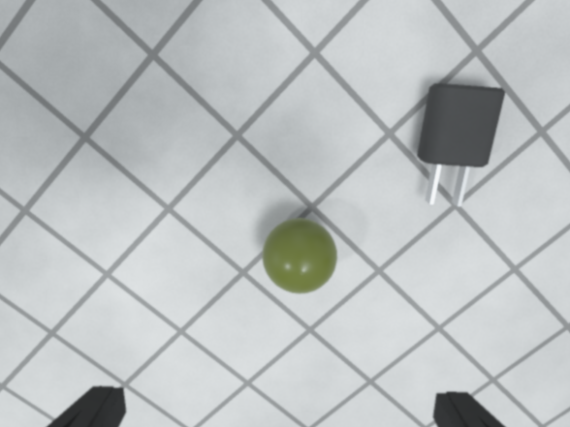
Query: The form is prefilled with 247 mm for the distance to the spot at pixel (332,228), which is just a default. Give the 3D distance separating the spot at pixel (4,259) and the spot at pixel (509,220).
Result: 251 mm.
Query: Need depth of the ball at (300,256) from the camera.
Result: 160 mm.
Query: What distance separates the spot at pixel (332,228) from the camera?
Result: 191 mm.
